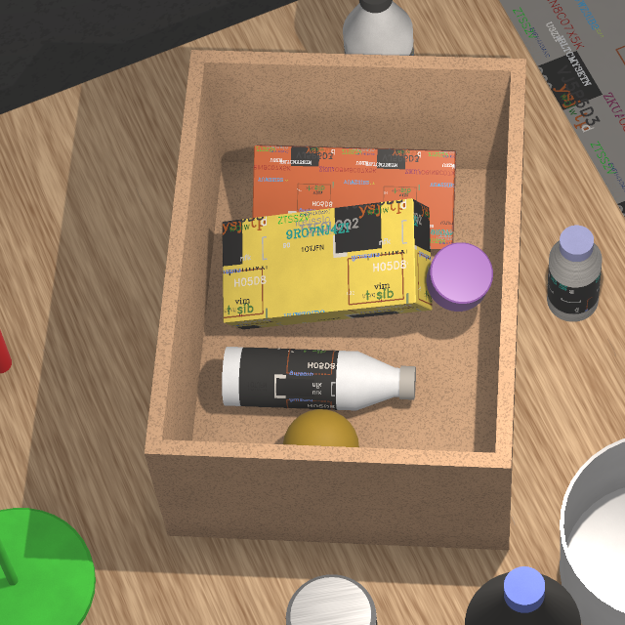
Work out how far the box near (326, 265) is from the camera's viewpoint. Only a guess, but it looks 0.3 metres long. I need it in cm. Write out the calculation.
True size: about 19.3 cm
Edges: (223, 274), (430, 253)
Size in pixels = sqrt((430 - 223)^2 + (274 - 253)^2) = 208 px
Focal length: about 2420 px
Distance from the camera = focal length * true size / size in pixels = 2420 * 19.3 / 208 = 224.5 cm
